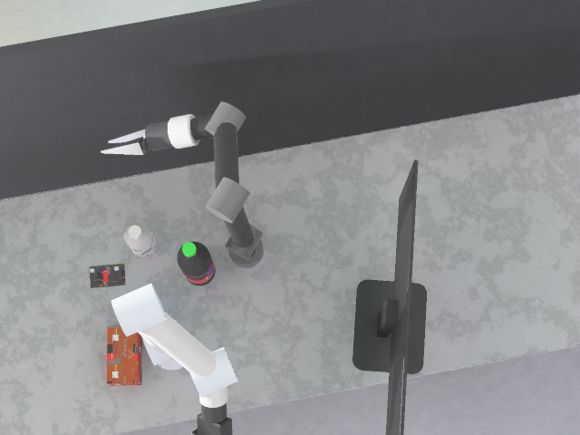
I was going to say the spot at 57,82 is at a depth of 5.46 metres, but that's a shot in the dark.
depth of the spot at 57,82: 2.66 metres
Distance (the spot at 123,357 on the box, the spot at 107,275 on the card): 0.23 metres
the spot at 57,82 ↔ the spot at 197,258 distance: 0.52 metres
